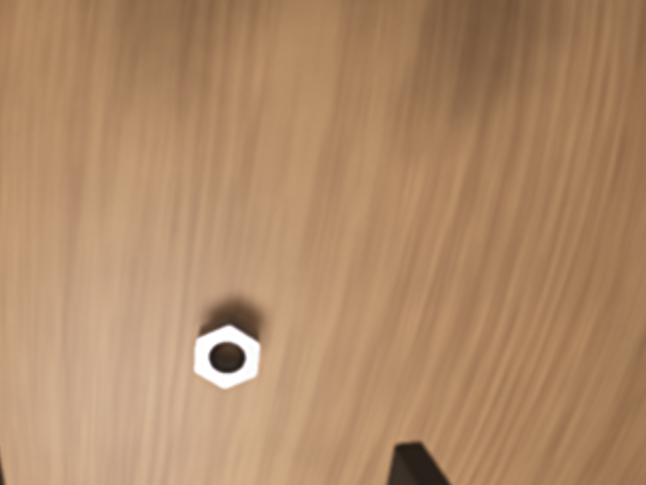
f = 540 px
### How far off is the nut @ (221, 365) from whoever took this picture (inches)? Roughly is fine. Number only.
7

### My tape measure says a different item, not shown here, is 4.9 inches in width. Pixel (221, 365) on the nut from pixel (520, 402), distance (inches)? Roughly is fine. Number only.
5

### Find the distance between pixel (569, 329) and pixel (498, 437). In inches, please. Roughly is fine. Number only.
2

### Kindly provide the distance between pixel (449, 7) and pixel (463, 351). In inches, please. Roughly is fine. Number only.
5

